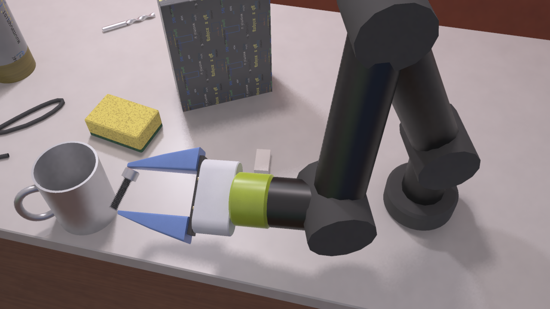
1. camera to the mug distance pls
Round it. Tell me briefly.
Its depth is about 65 cm.
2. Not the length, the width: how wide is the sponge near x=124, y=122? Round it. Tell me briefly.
The sponge near x=124, y=122: about 7 cm.
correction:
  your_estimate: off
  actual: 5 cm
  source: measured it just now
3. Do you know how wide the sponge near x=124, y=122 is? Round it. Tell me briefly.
5 cm, as you mentioned.
